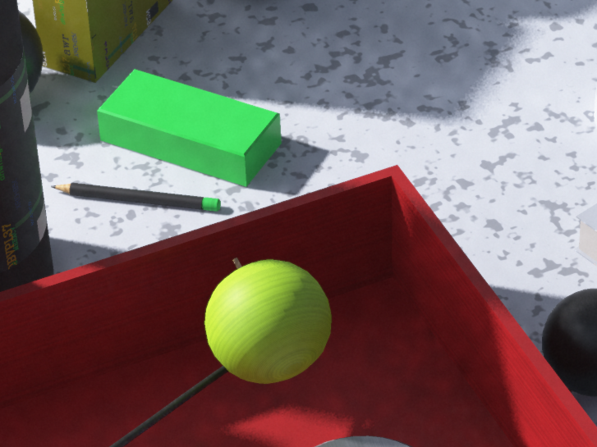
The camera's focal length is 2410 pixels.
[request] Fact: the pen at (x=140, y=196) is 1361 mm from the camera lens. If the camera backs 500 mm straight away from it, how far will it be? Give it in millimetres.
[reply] 1861 mm
